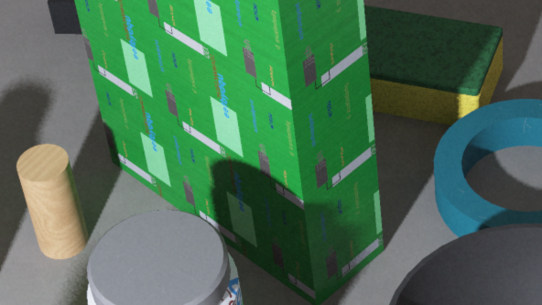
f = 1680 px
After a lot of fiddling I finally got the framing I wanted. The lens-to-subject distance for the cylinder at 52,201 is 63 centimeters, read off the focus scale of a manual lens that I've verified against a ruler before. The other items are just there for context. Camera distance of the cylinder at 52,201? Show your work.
Distance from the camera ≈ 63.0 cm (given)
Answer: 63.0 cm
